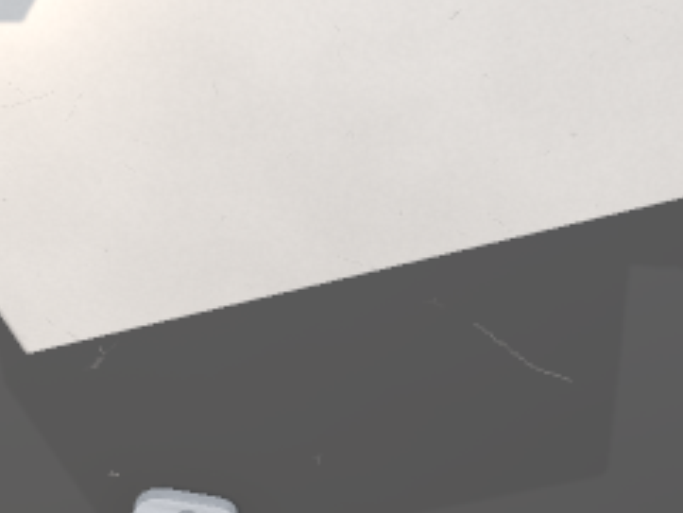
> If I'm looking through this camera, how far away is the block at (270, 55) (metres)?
0.16 metres
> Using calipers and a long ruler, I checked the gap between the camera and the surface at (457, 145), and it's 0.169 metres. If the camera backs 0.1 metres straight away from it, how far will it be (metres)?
0.269 metres
